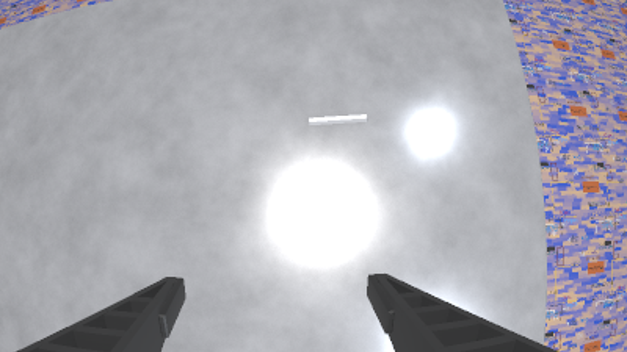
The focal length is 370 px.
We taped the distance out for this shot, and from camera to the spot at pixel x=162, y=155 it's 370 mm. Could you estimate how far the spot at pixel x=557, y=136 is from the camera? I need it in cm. 103.1 centimeters.
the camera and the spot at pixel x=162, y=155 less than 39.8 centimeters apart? Yes.
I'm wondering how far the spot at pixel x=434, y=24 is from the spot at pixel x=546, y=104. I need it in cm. 90.2 centimeters.
